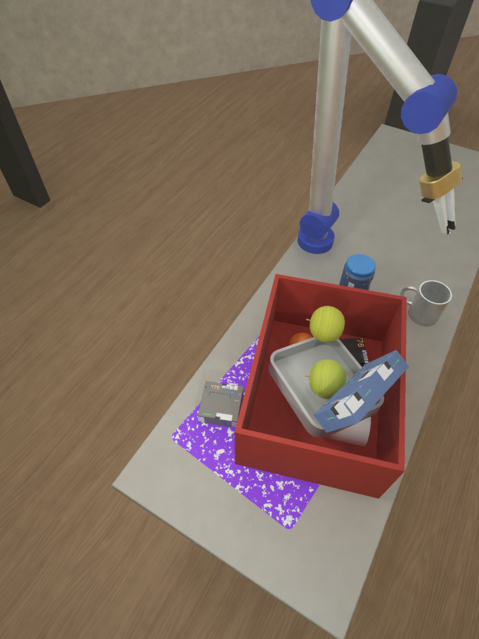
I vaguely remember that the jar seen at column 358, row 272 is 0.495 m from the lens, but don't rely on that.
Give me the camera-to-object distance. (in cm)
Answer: The jar seen at column 358, row 272 sits about 109.1 centimetres away.
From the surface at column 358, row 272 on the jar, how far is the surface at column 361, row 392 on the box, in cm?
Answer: The distance is about 41.3 centimetres.
